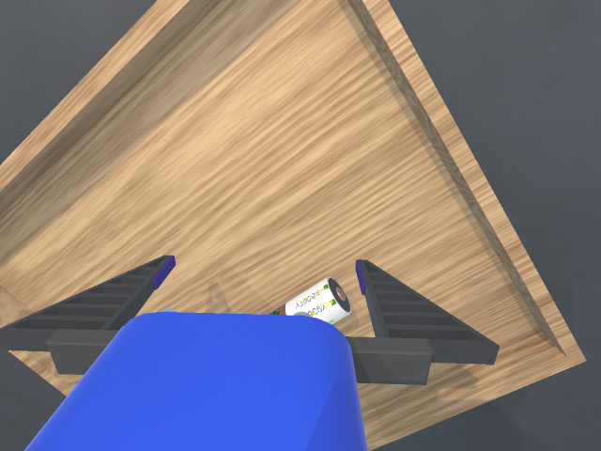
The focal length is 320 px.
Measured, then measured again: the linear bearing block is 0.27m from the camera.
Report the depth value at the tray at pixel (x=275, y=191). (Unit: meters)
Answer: 0.153
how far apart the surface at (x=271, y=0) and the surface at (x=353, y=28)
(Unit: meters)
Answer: 0.034
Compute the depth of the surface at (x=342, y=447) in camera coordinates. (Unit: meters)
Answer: 0.05
